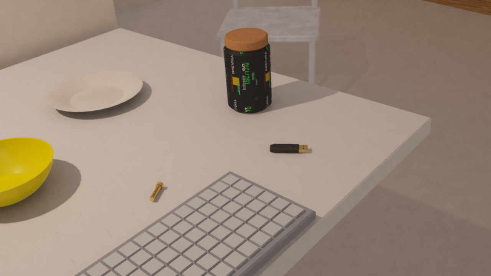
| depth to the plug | 682 mm |
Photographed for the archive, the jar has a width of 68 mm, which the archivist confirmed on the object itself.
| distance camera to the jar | 746 mm |
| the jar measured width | 68 mm |
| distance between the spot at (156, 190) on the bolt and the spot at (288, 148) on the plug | 184 mm |
